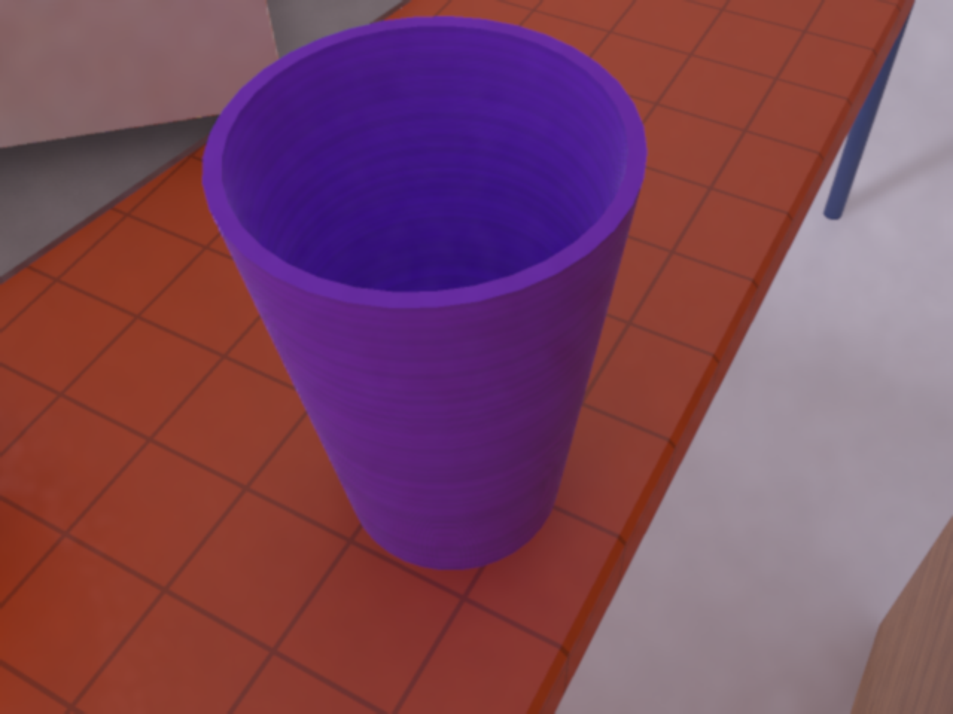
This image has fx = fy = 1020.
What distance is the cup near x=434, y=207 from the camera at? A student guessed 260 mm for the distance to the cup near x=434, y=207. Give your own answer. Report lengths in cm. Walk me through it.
True size ~ 9.5 cm
Endpoints: (359, 27), (567, 459)
Size in pixels = sqrt((567 - 359)**2 + (459 - 27)**2) = 479 px
Depth = focal length * true size / size in pixels = 1020 * 9.5 / 479 = 20.2 cm
